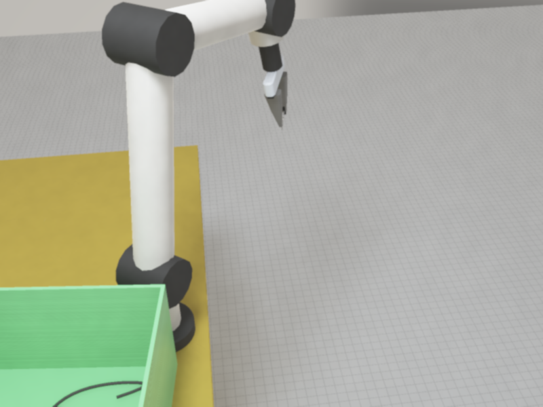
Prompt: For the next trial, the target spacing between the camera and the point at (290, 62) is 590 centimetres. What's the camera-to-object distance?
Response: 441.3 centimetres

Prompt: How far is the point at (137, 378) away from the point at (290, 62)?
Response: 345.9 centimetres

